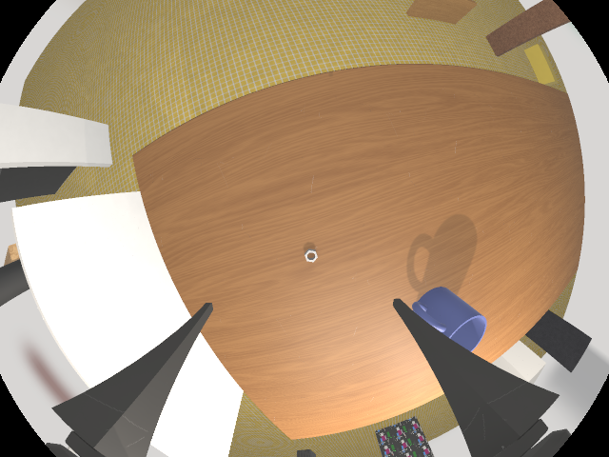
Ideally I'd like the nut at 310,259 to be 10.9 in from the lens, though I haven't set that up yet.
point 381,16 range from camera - 32.7 in
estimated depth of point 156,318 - 13.9 in
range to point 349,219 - 9.1 in
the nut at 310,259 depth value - 9.2 in
